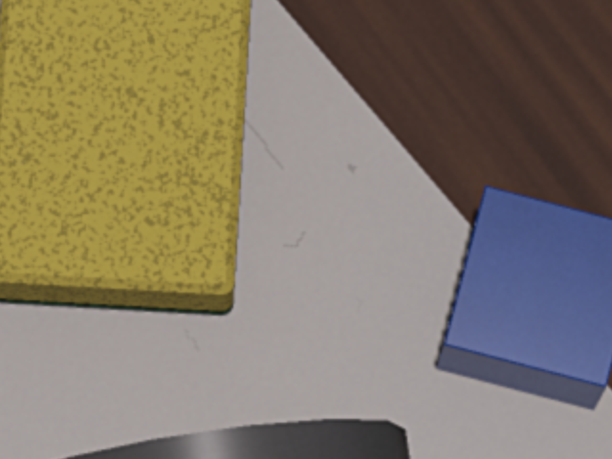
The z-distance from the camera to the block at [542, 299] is 112.7 centimeters.
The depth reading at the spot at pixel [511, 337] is 112.6 centimeters.
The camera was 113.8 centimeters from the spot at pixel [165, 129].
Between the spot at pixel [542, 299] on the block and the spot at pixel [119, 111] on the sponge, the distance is 10.8 centimeters.
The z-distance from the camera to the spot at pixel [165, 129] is 113.8 centimeters.
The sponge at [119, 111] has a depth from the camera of 113.9 centimeters.
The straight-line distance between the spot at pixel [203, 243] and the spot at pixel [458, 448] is 8.2 centimeters.
